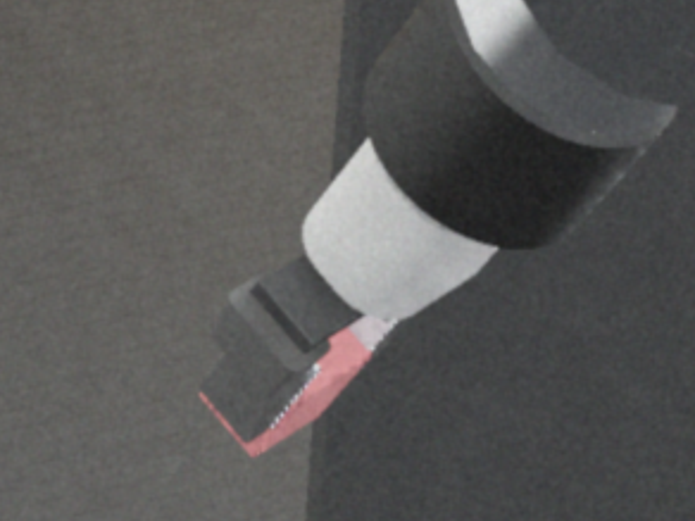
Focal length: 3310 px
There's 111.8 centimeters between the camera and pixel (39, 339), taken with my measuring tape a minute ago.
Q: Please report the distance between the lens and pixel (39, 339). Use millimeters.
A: The distance between the lens and pixel (39, 339) is 1118 millimeters.
